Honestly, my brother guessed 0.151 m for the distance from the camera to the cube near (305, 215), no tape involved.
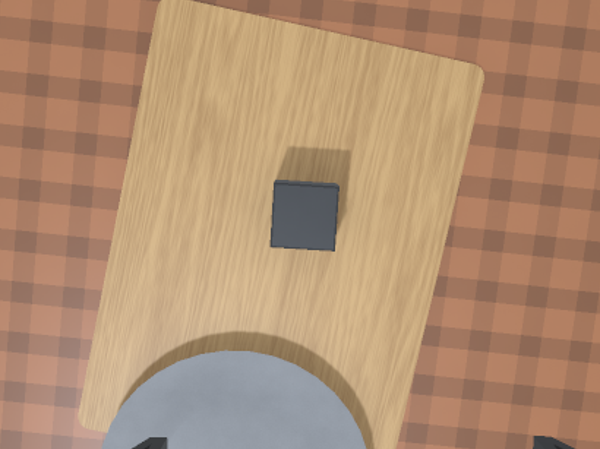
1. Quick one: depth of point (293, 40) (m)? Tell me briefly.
Around 0.458 m.
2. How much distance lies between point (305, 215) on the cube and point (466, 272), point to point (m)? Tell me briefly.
The distance is about 0.121 m.
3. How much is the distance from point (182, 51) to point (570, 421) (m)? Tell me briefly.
Just about 0.352 m.
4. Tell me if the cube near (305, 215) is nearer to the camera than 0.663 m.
yes
